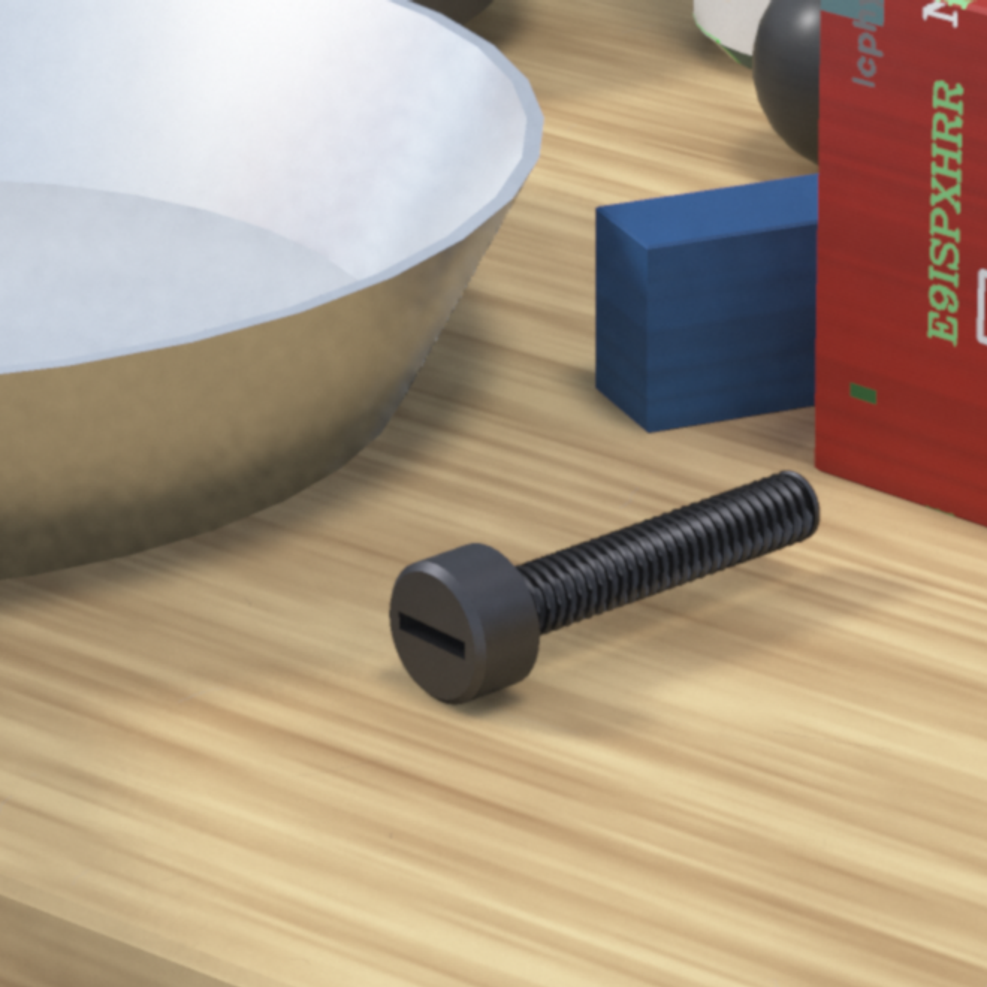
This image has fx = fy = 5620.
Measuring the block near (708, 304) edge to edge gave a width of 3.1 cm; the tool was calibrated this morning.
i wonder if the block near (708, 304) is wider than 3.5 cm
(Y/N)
N

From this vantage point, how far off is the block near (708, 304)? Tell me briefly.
77.9 cm.

